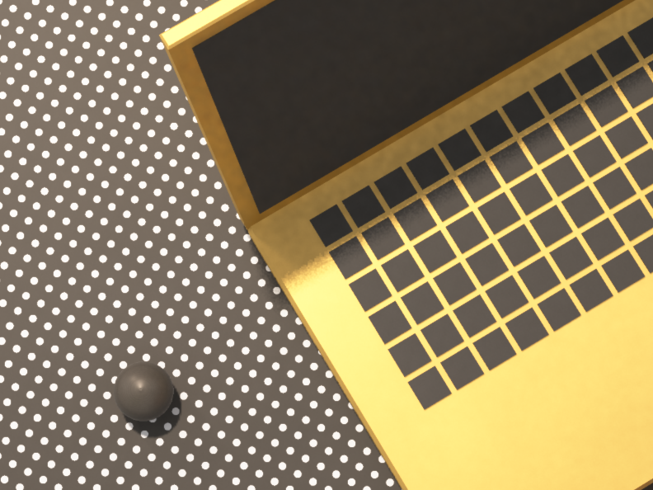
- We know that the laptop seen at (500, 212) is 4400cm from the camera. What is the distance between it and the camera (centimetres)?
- I think there's been a mix-up: it looks like 85.9cm, not 4400cm.
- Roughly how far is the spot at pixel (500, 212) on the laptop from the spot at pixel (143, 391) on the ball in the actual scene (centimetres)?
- 19.9cm
